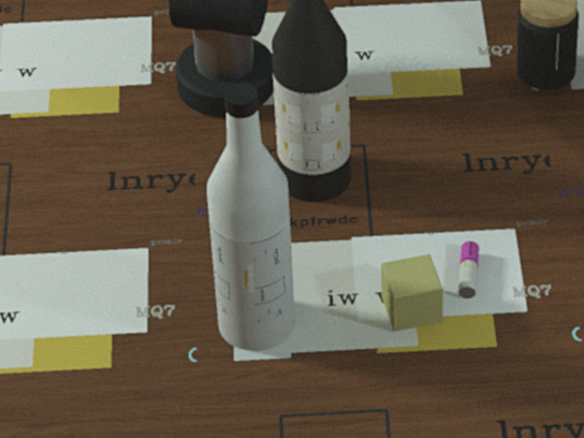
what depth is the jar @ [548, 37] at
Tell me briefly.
The depth of the jar @ [548, 37] is 2.5m.
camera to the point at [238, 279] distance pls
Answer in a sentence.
Seen from the camera, the point at [238, 279] lies at a depth of 2.23m.
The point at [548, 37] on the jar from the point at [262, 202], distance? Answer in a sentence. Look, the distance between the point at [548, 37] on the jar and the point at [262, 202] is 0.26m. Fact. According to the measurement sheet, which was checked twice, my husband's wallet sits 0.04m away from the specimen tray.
Taking depth into account, the point at [548, 37] on the jar and the point at [262, 202] are 0.26m apart.
